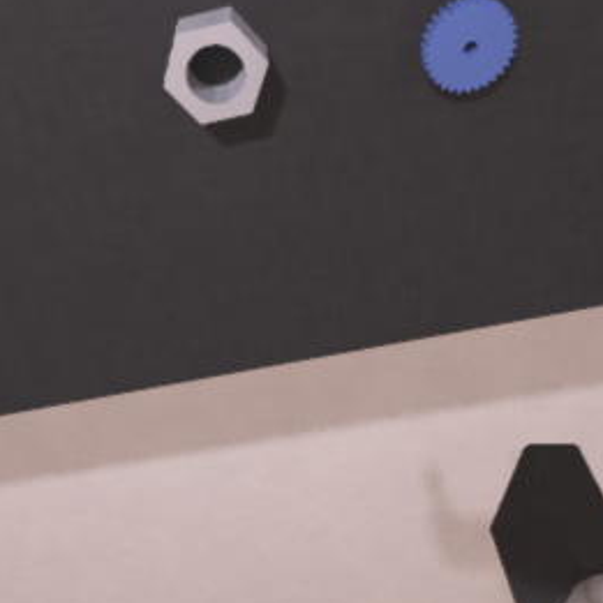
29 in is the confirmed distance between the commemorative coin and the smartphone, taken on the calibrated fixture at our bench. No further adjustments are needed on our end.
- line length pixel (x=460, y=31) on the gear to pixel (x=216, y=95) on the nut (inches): 4
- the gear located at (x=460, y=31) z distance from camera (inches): 12
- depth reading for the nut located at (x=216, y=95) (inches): 12
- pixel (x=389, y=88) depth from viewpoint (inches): 13
